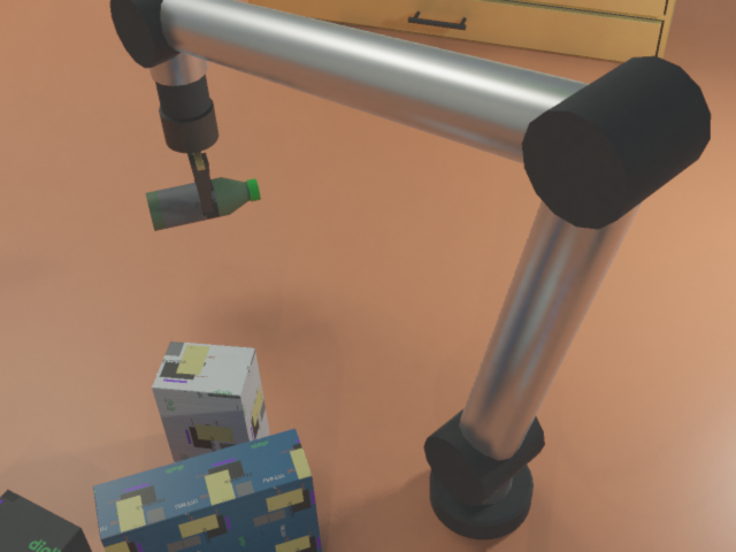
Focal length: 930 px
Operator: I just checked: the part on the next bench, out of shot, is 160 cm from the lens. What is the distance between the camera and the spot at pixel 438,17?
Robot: around 177.4 cm
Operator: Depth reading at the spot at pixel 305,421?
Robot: around 114.7 cm
